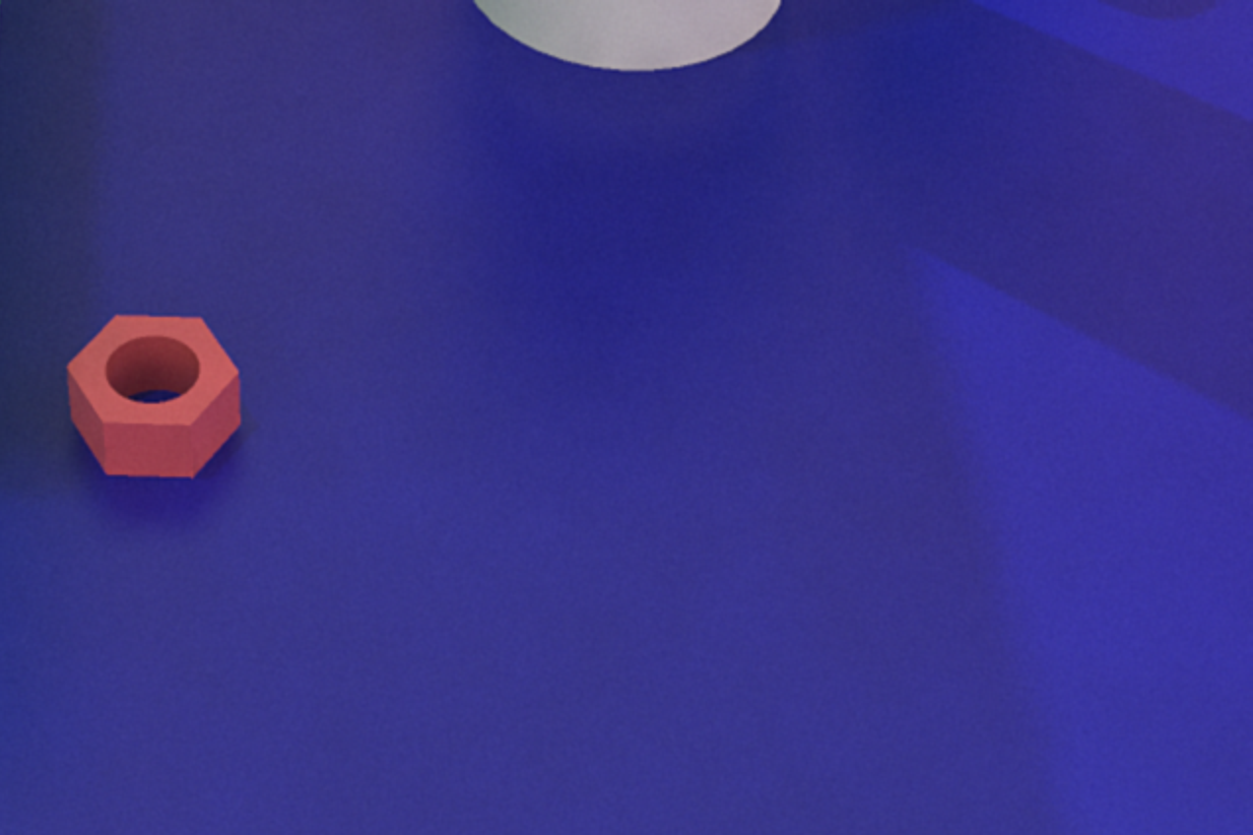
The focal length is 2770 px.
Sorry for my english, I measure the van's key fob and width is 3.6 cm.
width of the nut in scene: 2.2 cm
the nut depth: 36.6 cm
